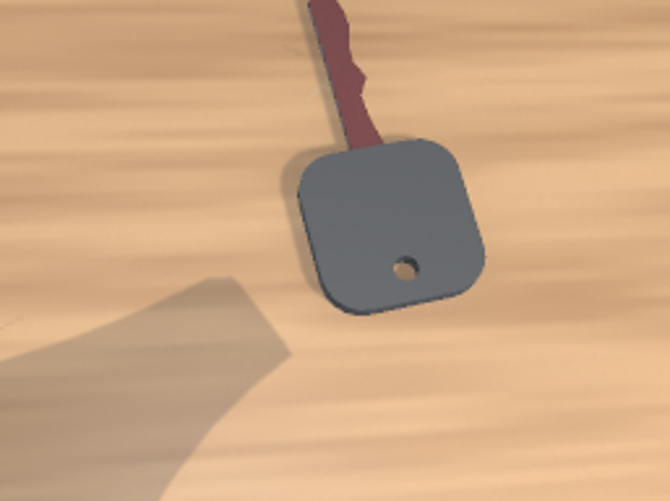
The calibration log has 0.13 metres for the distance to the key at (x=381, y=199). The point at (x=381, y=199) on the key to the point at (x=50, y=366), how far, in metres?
It comes to 0.042 metres.

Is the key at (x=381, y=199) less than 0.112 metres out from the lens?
No

